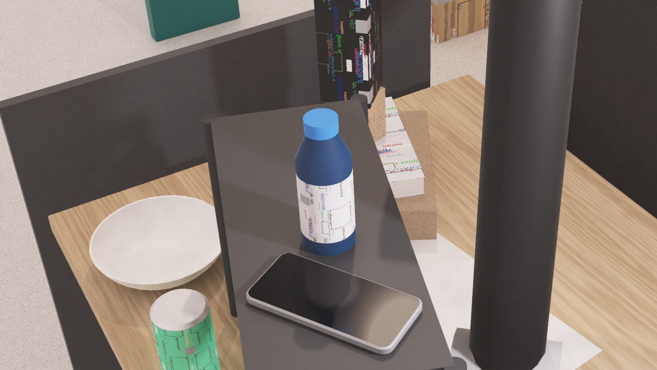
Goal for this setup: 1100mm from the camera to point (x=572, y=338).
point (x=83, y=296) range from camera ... 1776mm.
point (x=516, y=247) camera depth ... 907mm.
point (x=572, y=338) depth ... 1247mm.
